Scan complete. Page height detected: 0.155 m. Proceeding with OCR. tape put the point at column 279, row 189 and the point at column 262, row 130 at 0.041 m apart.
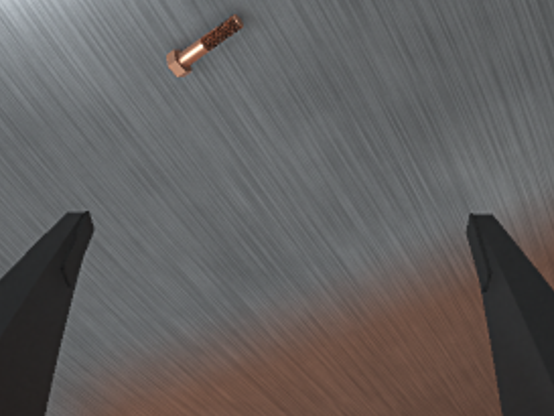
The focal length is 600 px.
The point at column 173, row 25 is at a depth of 0.29 m.
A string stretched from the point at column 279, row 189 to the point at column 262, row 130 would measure 0.041 m.
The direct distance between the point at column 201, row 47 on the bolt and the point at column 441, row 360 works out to 0.309 m.
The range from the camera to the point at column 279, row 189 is 0.351 m.
